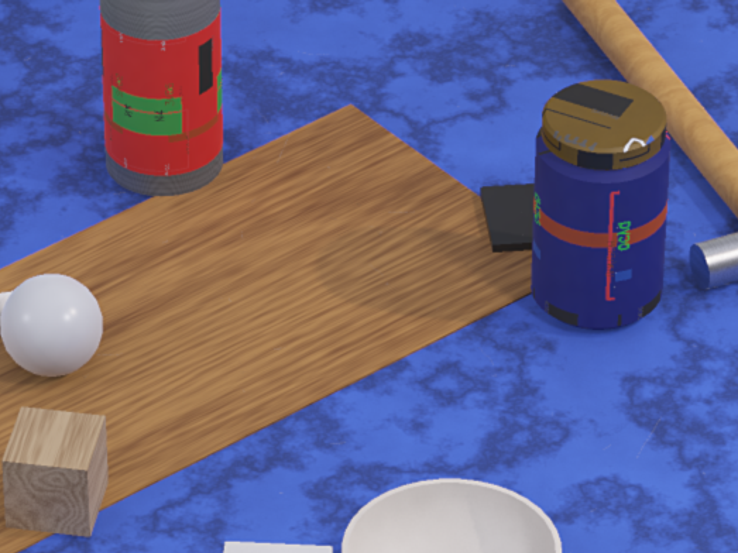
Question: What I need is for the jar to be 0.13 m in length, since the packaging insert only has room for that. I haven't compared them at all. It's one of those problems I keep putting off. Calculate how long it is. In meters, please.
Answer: Roughly 0.14 m at its longest.

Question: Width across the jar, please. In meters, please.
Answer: Looks like 0.07 m.

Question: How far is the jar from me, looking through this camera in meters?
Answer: I'd say 2.66 m.

